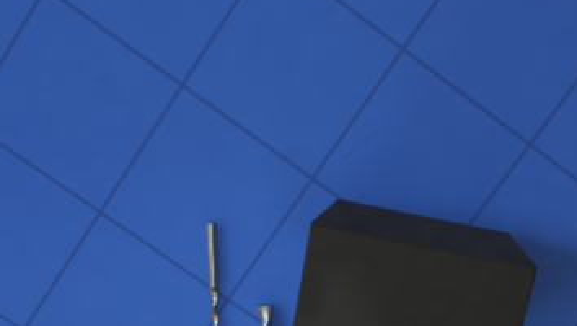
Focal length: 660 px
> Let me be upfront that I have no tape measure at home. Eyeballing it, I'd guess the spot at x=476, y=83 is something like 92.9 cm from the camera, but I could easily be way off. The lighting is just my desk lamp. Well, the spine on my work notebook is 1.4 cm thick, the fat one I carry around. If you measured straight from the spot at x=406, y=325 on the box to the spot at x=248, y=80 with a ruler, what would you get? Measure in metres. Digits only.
0.115
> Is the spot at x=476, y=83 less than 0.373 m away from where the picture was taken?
yes
